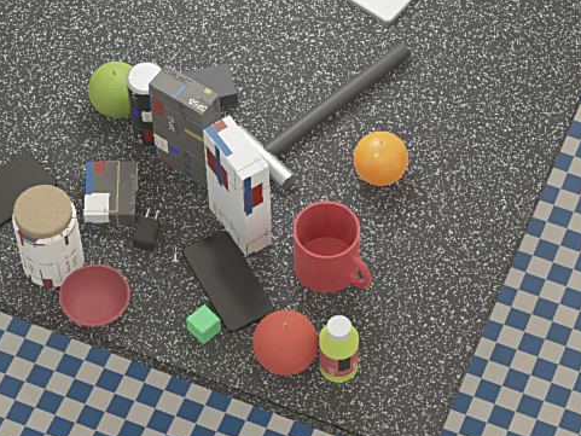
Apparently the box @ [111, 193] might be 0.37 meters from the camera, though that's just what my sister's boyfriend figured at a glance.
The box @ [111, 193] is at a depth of 2.9 meters.
